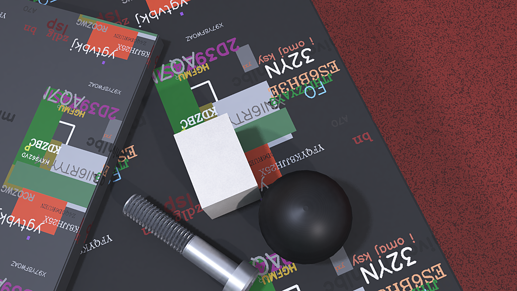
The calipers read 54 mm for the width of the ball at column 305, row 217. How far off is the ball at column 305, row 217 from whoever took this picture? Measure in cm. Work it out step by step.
Actual size = 5.4 cm (given)
Edges: (271, 183), (338, 250)
Size in the image = sqrt((338 - 271)^2 + (250 - 183)^2) = 95 px
Focal length ≈ 550 px
Depth = focal length * actual size / size in the image = 550 * 5.4 / 95 = 31.3 cm
